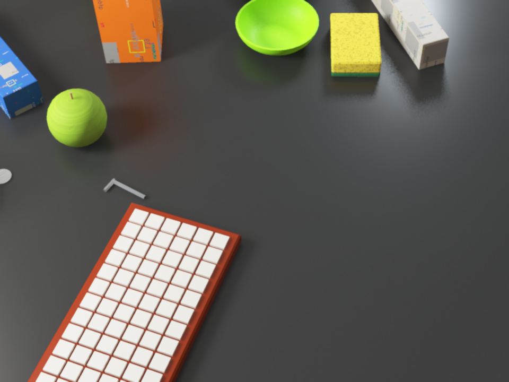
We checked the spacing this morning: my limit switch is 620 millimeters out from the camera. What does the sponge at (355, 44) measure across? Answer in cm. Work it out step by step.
Distance ≈ 113.1 cm
Edges: (330, 44), (379, 44)
Size in the image = 379 - 330 = 49 px
Focal length ≈ 910 px
Physical size = distance × size in the image / focal length = 113.1 × 49 / 910 = 6.1 cm
